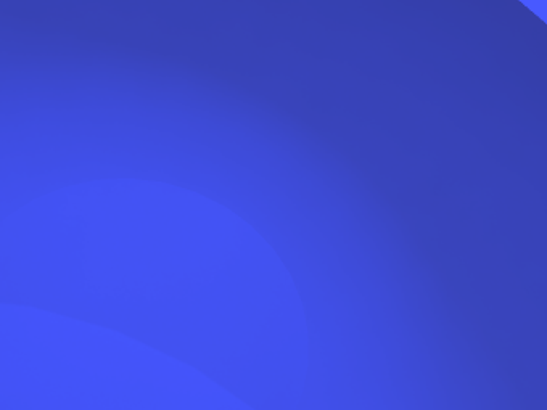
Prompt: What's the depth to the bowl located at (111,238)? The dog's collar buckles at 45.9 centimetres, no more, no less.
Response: The z-distance from the camera to the bowl located at (111,238) is 15.2 centimetres.

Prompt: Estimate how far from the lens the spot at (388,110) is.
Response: In camera coordinates, the spot at (388,110) has a depth of 13.6 centimetres.

